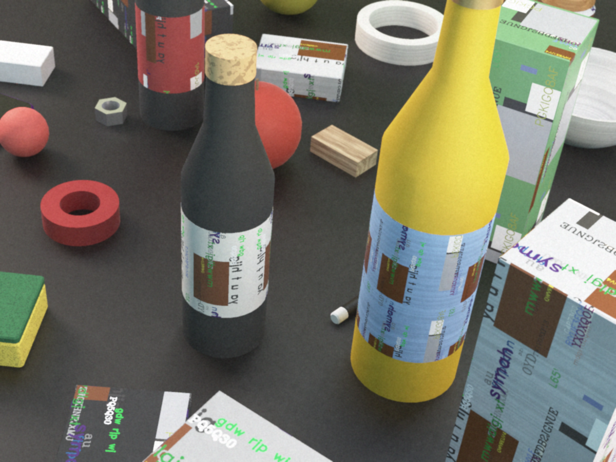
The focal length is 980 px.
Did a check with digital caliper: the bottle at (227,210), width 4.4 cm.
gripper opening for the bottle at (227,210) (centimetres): 4.4
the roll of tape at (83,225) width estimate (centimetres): 4.6
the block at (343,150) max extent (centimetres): 4.5
